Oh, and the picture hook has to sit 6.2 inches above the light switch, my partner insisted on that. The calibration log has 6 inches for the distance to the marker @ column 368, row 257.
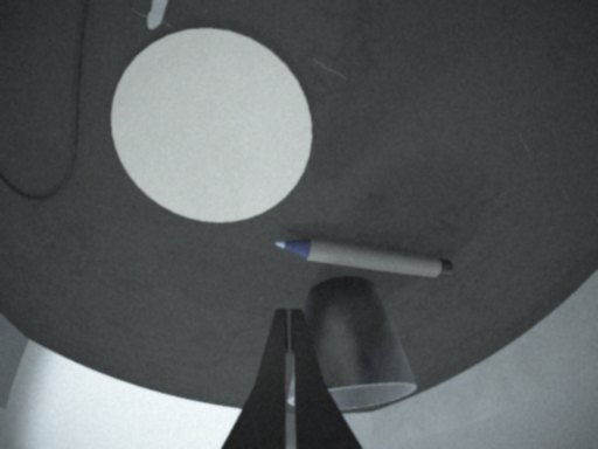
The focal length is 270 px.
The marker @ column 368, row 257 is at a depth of 6 inches.
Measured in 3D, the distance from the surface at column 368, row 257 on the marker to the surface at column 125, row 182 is 6 inches.
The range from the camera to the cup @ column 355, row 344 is 5 inches.
